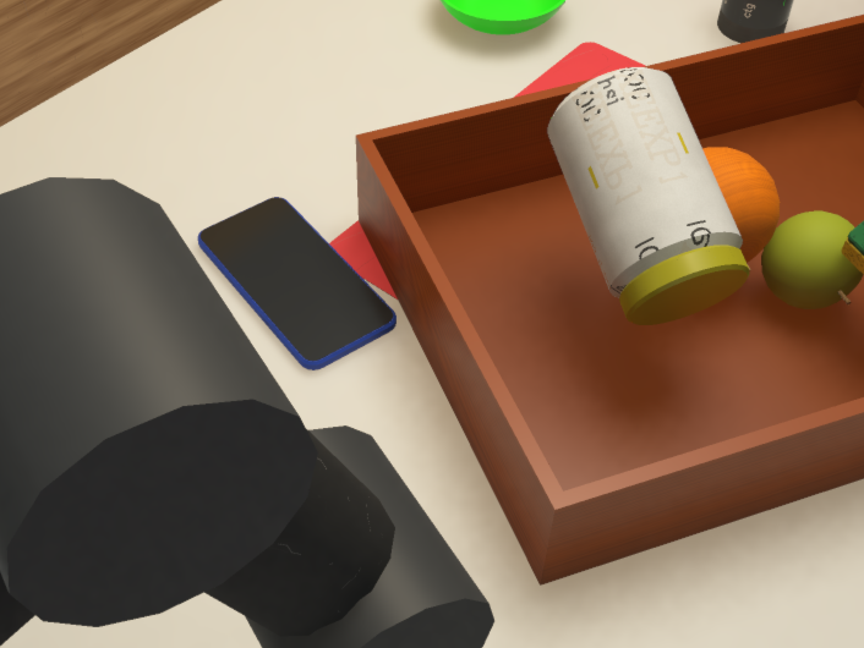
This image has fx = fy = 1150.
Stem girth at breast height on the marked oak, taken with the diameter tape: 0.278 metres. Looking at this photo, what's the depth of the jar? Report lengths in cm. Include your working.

True size ~ 14.3 cm
Edge pixels: (600, 75), (694, 312)
Size in the image = sqrt((694 - 600)**2 + (312 - 75)**2) = 255 px
Distance = focal length * true size / size in the image = 1150 * 14.3 / 255 = 64.5 cm
